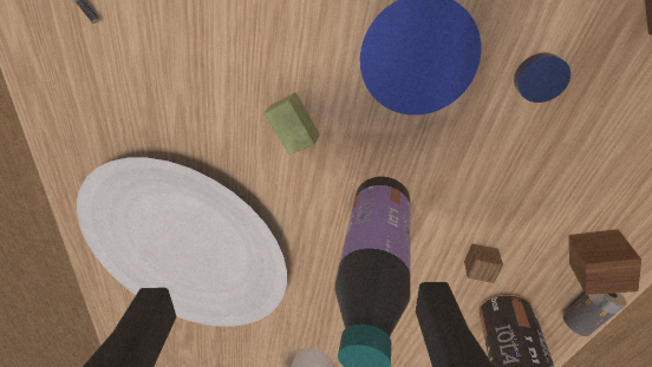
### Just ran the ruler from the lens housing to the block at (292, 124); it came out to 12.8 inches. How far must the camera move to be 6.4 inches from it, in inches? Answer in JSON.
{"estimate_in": 6.4}

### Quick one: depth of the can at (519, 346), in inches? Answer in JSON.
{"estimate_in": 14.1}

